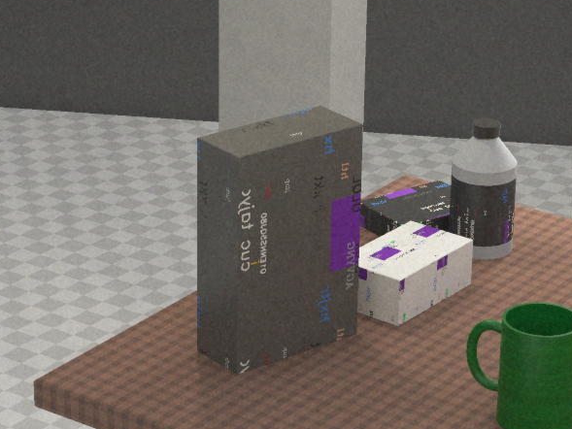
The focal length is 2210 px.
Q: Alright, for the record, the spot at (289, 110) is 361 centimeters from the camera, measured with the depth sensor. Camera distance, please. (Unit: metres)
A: 3.61 metres
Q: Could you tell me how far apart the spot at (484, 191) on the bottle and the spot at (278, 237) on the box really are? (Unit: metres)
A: around 0.33 metres
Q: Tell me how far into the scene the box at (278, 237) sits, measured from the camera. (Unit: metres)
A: around 2.05 metres
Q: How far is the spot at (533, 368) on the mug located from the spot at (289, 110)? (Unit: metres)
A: around 1.71 metres
